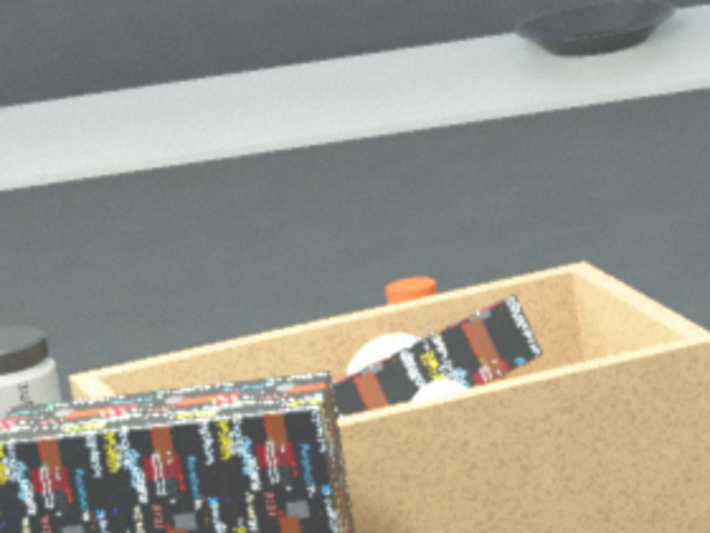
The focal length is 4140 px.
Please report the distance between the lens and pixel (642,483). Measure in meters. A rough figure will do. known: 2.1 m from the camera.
2.1 m
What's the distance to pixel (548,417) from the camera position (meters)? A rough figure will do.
2.1 m
